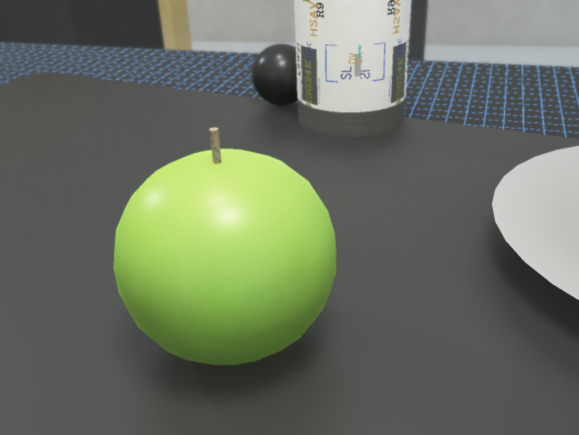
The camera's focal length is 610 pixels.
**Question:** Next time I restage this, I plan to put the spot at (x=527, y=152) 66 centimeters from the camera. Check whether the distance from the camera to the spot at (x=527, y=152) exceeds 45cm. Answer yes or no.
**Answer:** No

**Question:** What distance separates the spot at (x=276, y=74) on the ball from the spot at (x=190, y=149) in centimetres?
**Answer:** 7.8cm

